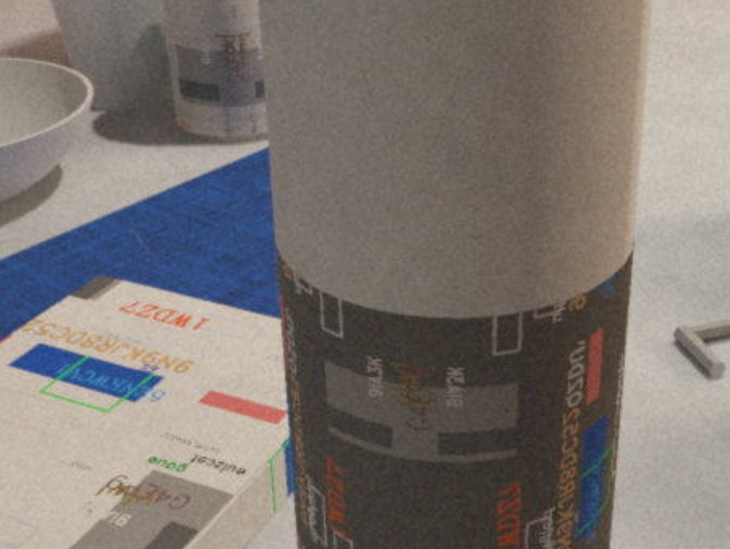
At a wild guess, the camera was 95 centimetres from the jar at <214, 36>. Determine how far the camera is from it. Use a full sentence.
The distance from the camera to the jar at <214, 36> is 69.6 centimetres.
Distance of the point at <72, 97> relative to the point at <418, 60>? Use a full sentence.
As the crow flies, the point at <418, 60> to the point at <72, 97> is 52.5 centimetres.
